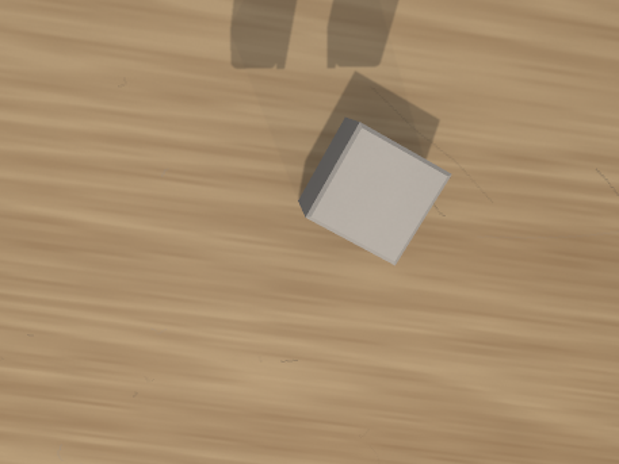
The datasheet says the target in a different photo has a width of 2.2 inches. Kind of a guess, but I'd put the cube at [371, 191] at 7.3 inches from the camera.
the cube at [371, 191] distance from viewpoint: 8.3 inches.
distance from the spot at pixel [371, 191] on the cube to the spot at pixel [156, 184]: 3.1 inches.
